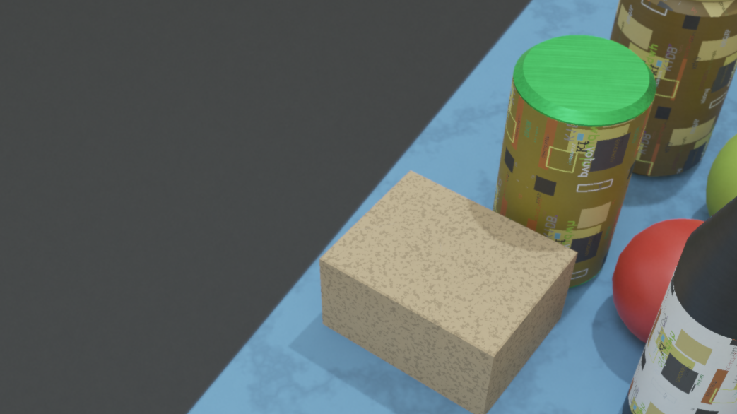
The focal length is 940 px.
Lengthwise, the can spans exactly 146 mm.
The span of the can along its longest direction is 146 mm.
